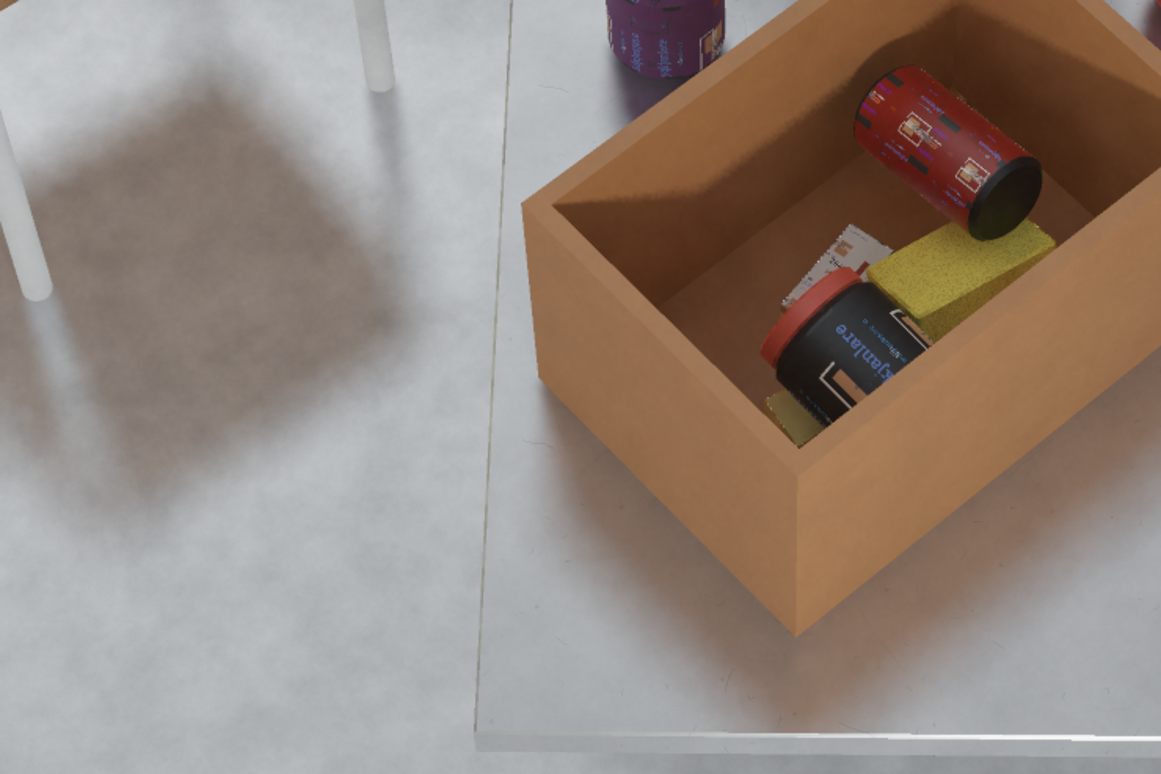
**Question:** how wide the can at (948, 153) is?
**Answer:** 0.2 feet

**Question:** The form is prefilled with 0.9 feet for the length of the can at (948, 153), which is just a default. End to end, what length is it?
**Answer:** 0.4 feet

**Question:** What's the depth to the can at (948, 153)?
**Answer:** 8.8 feet

